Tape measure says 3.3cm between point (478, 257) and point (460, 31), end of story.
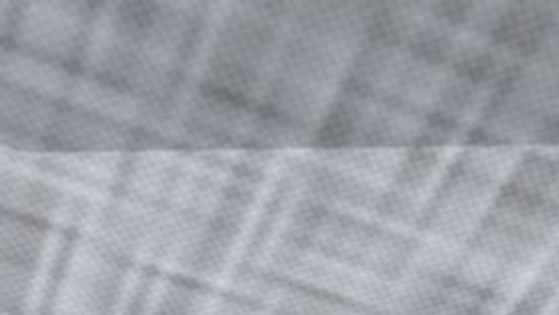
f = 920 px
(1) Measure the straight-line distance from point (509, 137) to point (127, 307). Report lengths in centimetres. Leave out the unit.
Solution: 5.8
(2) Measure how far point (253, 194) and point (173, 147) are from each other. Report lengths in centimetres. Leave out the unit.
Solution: 1.1
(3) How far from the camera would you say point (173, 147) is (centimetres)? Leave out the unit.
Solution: 11.4
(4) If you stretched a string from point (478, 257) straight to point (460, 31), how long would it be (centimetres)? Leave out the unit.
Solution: 3.3
